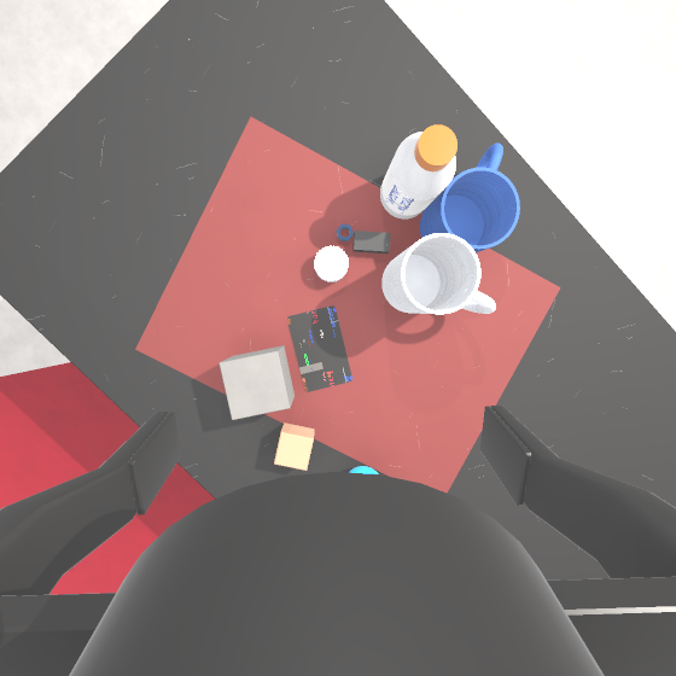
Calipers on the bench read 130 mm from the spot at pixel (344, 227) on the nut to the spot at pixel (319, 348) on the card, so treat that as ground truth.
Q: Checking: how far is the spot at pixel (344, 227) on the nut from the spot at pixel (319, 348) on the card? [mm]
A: The answer is 130 mm.
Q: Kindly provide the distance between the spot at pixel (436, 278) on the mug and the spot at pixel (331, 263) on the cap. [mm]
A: Straight line: 115 mm.
